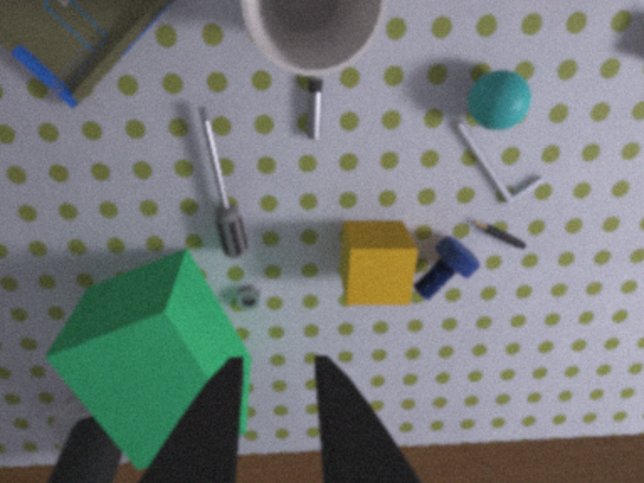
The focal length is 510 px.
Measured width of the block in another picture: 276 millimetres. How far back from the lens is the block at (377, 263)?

392 millimetres

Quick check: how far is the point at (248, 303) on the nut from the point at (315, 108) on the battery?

183 millimetres

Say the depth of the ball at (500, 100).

353 millimetres

